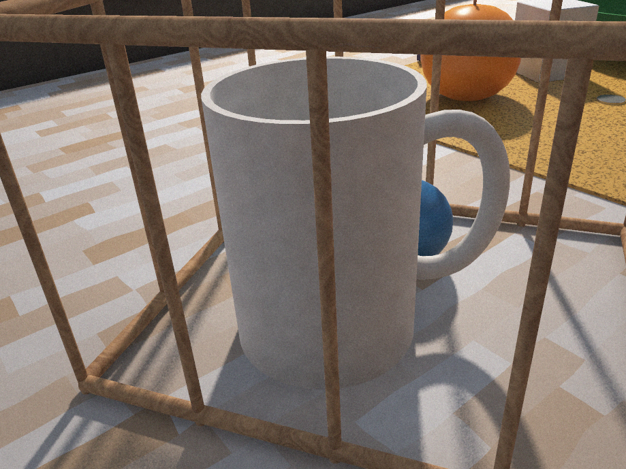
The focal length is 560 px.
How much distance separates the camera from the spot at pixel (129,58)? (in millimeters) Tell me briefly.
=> 678 mm from the camera.
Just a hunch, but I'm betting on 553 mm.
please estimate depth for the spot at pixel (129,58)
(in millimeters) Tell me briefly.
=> Approximately 678 mm.
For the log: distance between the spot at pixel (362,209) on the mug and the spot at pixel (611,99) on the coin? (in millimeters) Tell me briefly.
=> roughly 382 mm
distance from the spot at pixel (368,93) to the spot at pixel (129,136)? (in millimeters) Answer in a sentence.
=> I get 108 mm.
